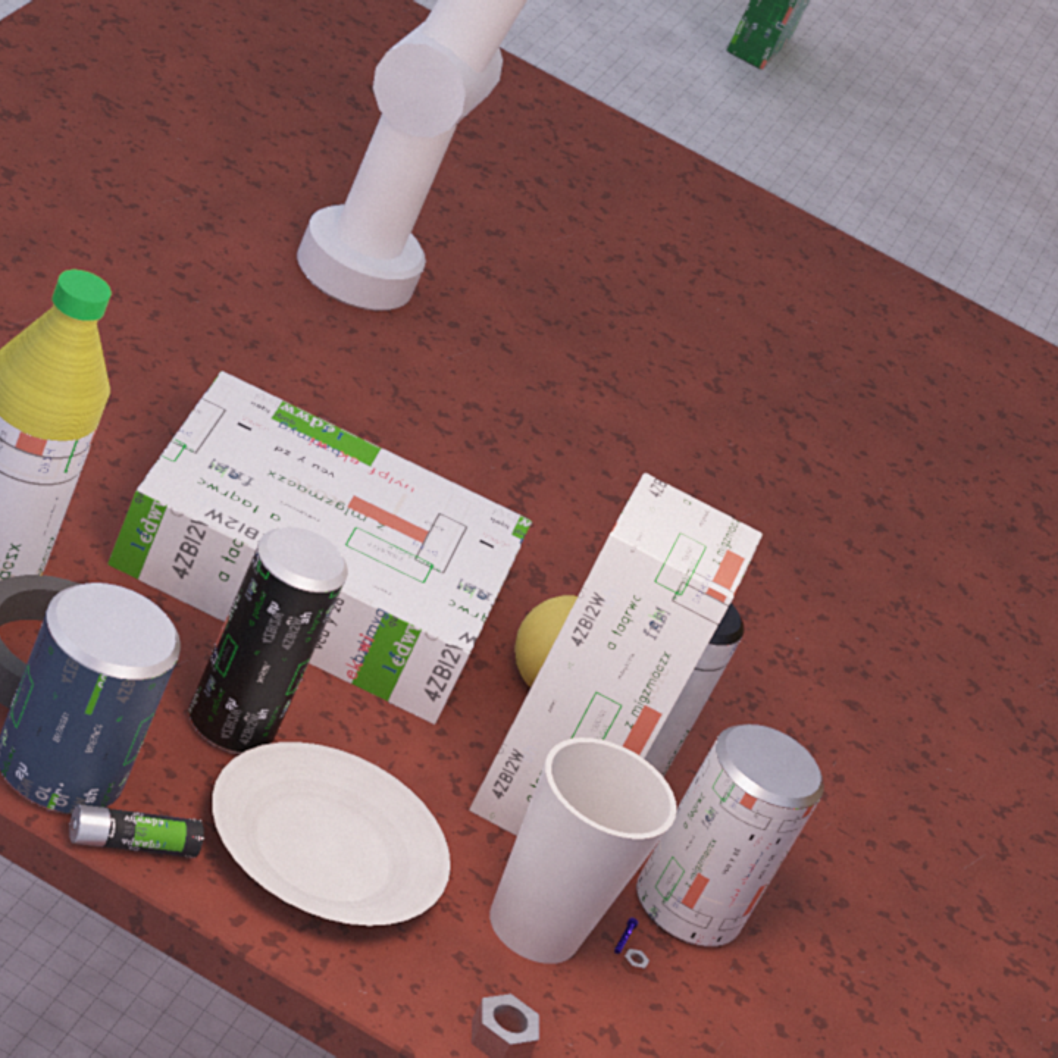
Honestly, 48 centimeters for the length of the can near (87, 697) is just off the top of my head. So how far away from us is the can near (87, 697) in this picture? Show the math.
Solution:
Real span ≈ 12.7 cm
Edges: (43, 807), (129, 590)
Span in pixels = sqrt((129 - 43)^2 + (807 - 590)^2) = 233 px
Focal length ≈ 2960 px
Depth = focal length * real span / span in pixels = 2960 * 12.7 / 233 = 161.3 cm
